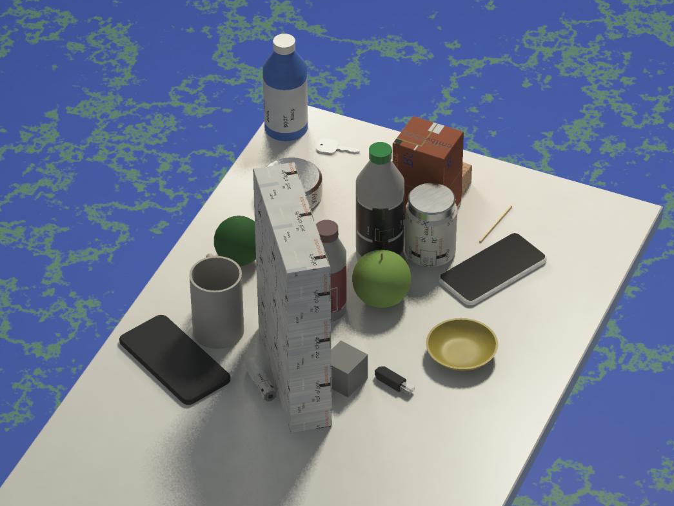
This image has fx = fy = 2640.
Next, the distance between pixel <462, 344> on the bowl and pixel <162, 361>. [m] 0.39 m
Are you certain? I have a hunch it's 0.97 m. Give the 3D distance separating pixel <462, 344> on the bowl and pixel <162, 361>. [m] 0.39 m
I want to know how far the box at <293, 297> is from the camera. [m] 3.14 m
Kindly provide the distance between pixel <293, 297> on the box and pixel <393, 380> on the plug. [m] 0.26 m
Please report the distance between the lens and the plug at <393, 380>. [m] 3.34 m
